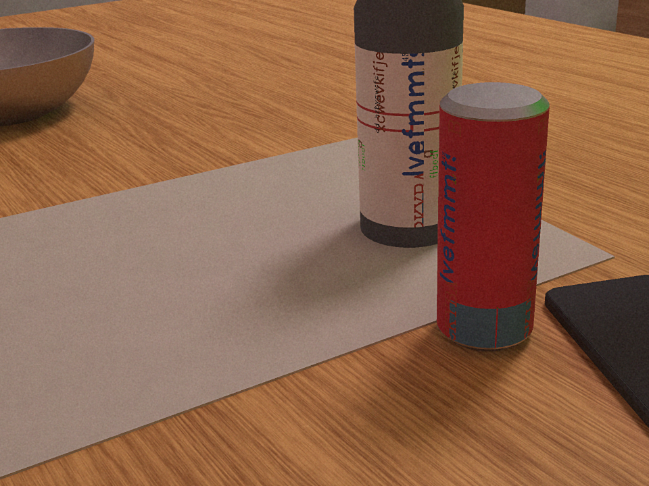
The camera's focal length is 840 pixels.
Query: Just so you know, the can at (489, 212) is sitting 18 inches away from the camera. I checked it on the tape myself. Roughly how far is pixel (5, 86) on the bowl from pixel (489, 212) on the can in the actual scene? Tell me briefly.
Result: 24 inches
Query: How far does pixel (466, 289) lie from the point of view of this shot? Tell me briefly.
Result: Depth: 19 inches.
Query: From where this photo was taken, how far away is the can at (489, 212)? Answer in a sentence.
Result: The stated value is 18 inches.
